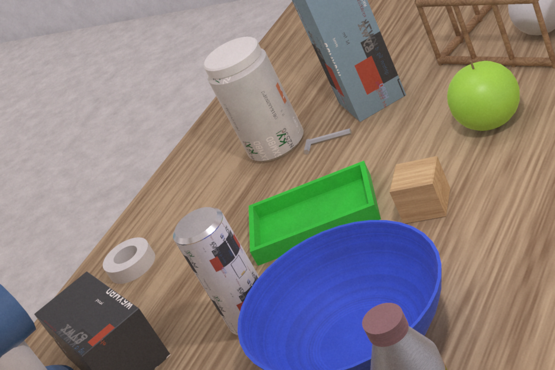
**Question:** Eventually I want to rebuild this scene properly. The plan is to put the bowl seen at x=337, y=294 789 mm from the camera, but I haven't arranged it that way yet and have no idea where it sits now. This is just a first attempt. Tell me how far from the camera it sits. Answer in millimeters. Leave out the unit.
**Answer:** 922

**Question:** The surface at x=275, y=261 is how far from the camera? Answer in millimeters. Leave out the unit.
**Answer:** 919

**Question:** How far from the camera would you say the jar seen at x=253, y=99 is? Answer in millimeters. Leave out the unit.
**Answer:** 1157

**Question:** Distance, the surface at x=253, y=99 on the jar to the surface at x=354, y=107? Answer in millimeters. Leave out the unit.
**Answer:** 129

